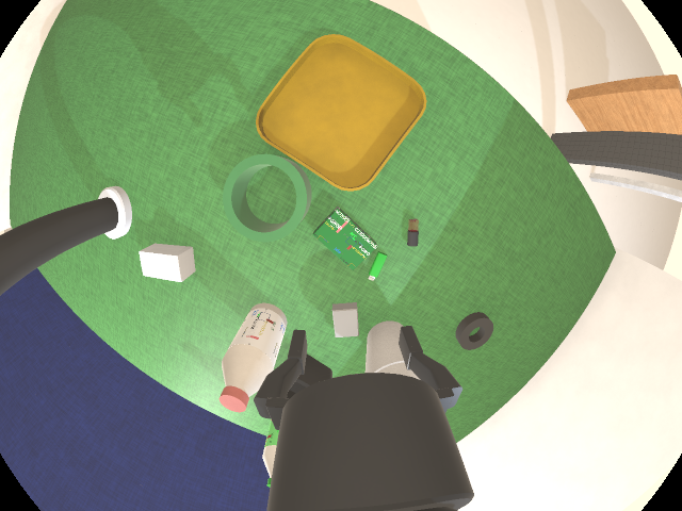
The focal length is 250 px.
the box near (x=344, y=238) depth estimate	29.6 cm
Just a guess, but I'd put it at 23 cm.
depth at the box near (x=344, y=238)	29.6 cm
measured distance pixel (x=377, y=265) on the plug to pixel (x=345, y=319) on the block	8.9 cm
